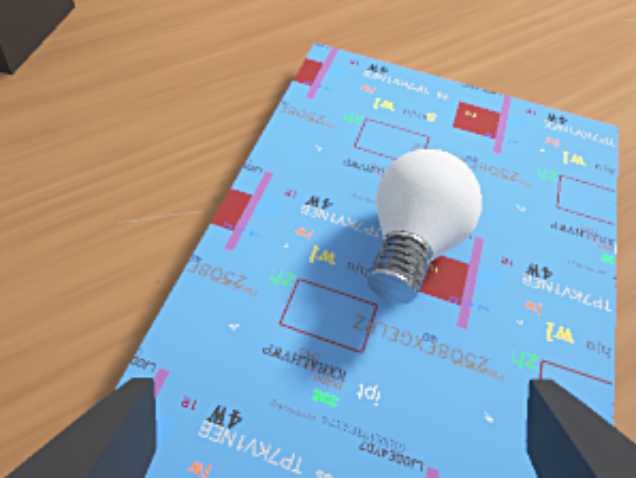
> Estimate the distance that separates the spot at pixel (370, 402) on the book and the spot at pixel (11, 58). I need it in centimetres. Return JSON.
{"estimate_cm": 18}
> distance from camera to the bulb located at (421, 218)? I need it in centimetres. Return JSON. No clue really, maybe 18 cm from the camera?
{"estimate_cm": 16.6}
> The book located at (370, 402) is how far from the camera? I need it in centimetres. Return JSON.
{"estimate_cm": 16.3}
